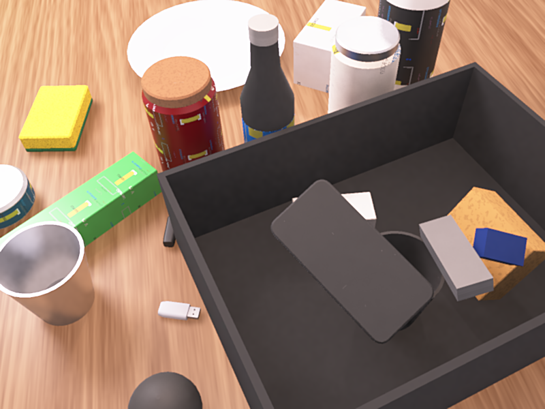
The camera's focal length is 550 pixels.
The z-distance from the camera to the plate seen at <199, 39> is 35.7 inches.
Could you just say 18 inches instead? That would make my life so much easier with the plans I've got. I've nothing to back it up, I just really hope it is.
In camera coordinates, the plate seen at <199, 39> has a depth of 35.7 inches.
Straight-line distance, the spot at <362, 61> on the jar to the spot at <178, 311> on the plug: 13.9 inches.
